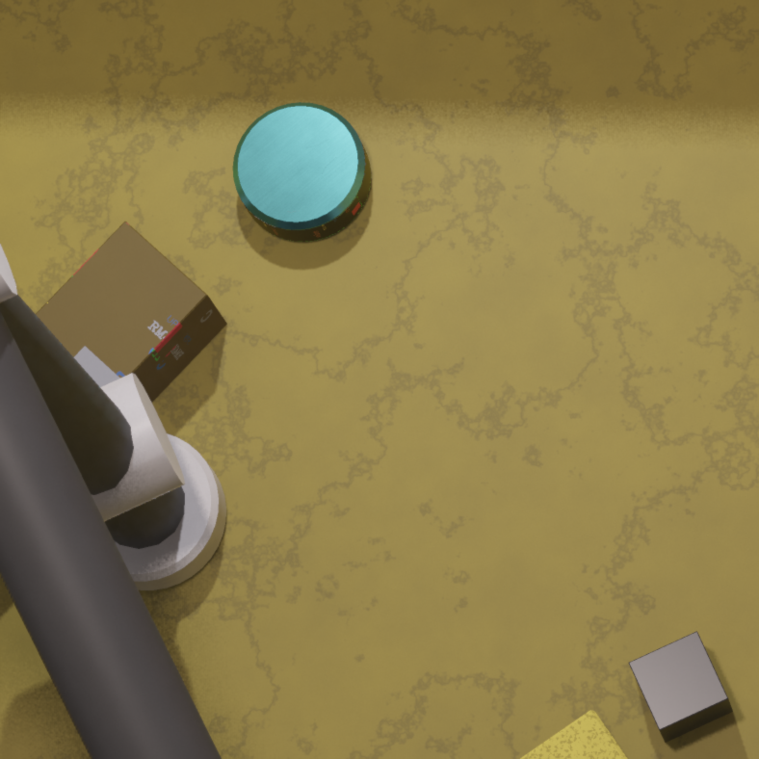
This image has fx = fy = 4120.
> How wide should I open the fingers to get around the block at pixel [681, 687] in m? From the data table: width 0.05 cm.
About 0.05m, going by the photo. Is 0.05 cm a typo?
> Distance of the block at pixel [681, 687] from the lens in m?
2.5m
